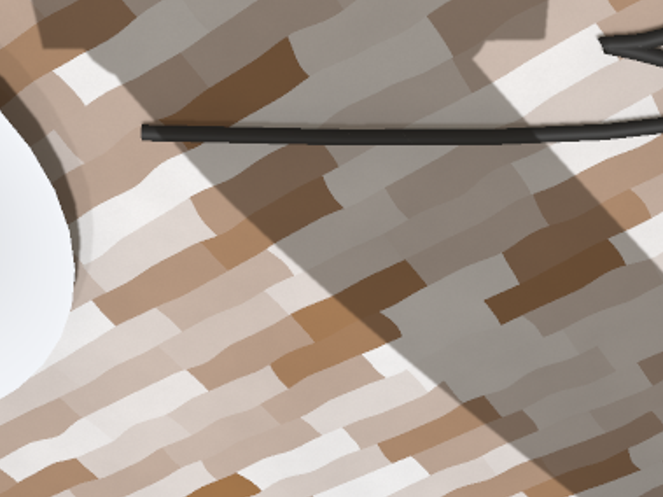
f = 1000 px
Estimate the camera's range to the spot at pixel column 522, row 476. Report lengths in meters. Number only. 0.393
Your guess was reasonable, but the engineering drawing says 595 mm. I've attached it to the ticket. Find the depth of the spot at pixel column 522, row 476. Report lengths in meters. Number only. 0.595
